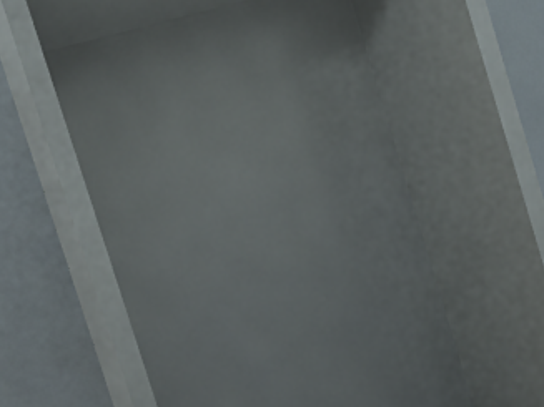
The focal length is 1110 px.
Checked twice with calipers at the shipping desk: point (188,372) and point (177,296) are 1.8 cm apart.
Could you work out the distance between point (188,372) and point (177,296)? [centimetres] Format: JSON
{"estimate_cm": 1.8}
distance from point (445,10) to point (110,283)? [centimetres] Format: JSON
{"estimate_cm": 8.7}
